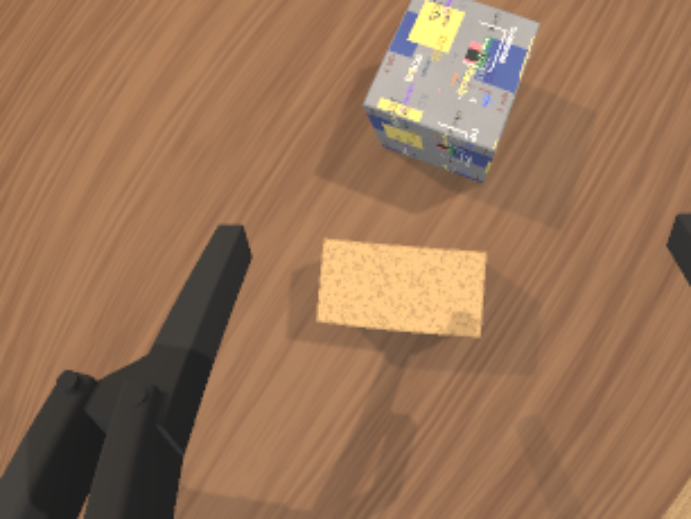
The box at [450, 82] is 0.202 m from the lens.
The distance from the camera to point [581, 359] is 0.253 m.
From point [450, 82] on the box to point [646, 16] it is 0.179 m.
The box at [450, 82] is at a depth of 0.202 m.
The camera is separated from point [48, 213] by 0.334 m.
